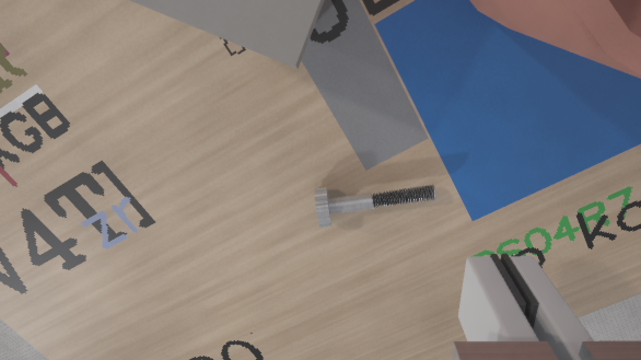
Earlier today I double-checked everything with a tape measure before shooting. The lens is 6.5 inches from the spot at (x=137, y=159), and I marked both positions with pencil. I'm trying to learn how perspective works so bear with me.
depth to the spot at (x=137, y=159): 6.5 inches
